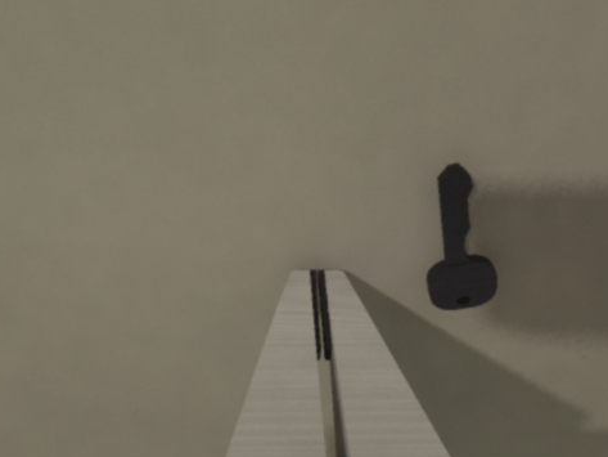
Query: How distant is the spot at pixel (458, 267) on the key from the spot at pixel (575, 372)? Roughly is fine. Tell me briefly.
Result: Straight line: 8 cm.
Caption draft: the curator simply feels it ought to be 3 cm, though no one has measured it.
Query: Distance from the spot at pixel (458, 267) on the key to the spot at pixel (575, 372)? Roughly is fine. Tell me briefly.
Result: ~8 cm
